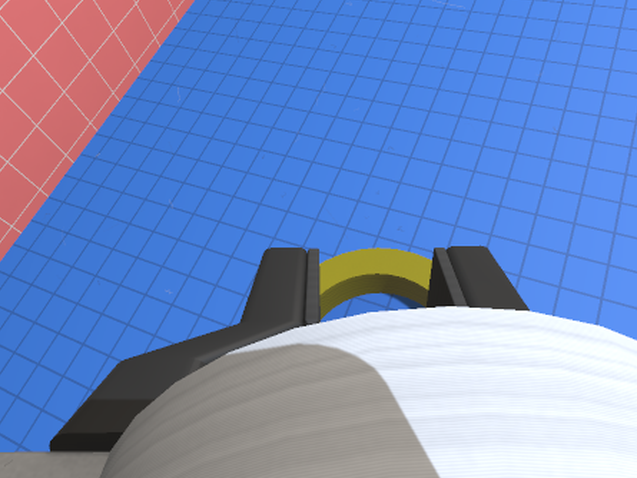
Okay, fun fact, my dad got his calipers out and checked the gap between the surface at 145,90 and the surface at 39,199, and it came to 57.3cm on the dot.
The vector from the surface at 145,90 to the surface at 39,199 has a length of 57.3cm.
